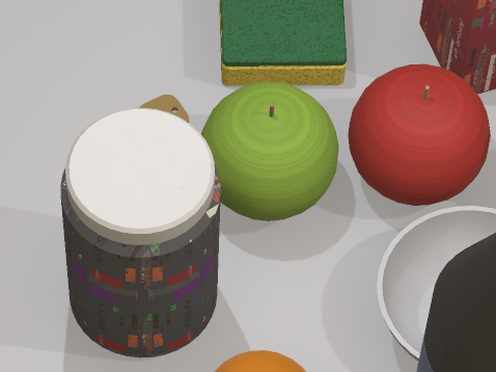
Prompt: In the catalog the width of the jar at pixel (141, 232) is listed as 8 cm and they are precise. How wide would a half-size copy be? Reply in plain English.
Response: That would be 4 cm.

